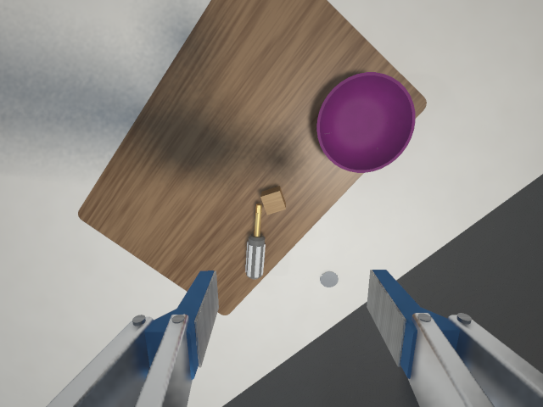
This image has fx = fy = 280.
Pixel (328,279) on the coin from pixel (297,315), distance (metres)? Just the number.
0.074
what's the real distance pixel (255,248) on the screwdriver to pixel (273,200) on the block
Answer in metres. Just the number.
0.067
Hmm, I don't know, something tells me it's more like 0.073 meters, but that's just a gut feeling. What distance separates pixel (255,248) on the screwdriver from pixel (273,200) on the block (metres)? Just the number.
0.067
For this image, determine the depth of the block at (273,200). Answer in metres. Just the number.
0.325
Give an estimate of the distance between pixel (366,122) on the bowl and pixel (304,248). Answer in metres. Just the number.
0.173
